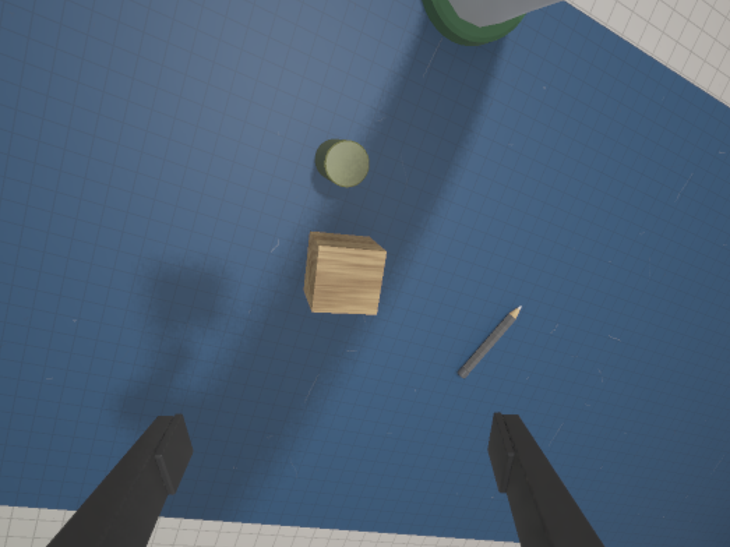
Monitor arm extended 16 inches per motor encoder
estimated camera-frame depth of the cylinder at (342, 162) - 12.6 inches
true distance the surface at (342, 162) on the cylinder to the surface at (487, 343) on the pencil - 9.5 inches
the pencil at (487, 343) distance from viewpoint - 17.7 inches
